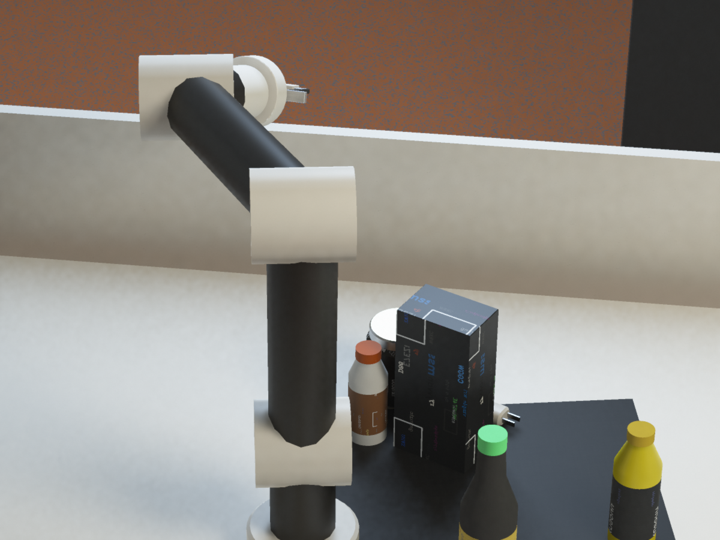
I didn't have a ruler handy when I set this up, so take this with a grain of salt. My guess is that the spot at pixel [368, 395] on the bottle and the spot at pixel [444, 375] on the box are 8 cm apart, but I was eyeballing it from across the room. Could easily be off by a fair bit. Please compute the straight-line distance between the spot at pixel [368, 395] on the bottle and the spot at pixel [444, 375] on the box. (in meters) 0.11 m
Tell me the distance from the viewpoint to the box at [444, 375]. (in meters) 2.64 m
